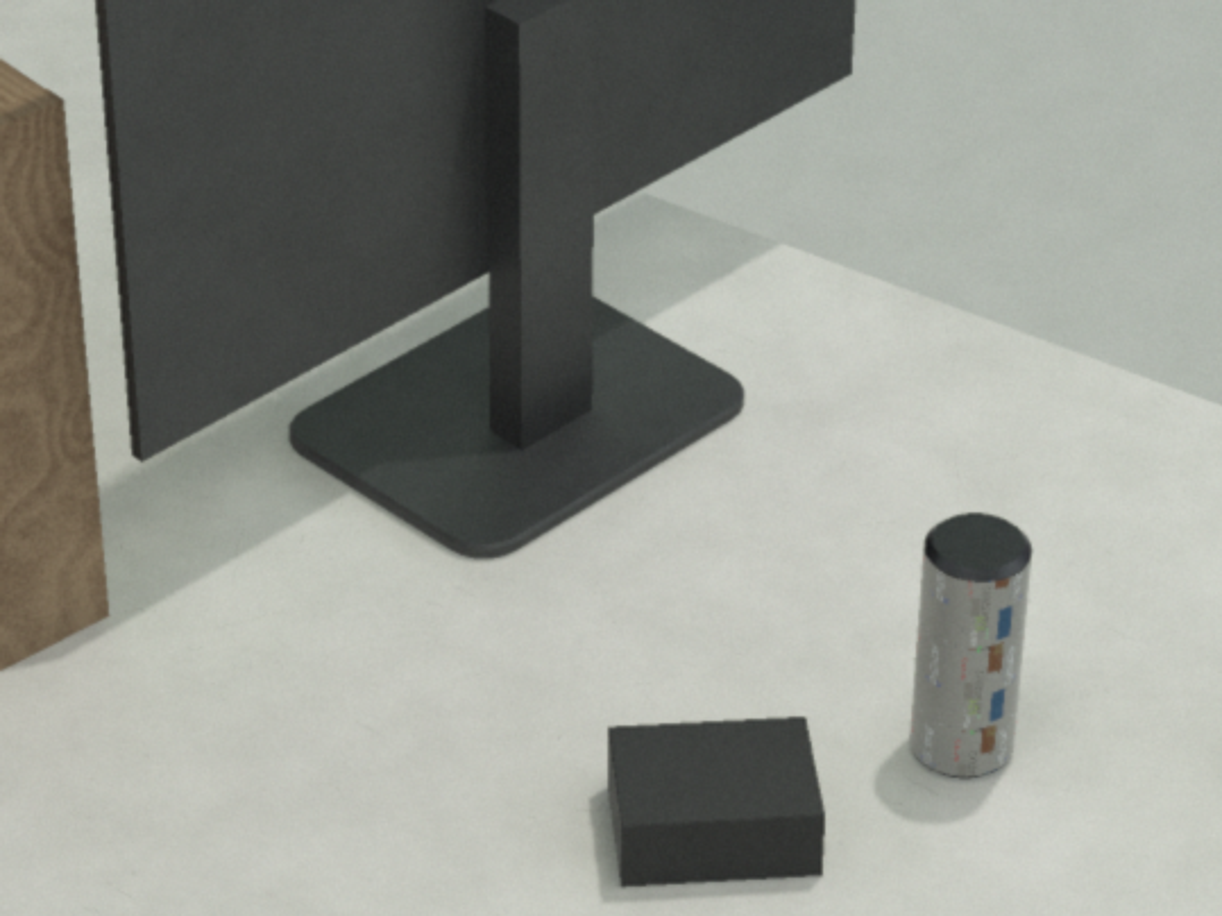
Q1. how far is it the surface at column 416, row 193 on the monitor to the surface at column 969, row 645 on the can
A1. 0.38 m

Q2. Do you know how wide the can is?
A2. 0.05 m

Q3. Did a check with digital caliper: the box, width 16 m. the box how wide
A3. Roughly 0.1 m. The 16 m figure must have the wrong number or unit.

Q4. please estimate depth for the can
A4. 1.94 m

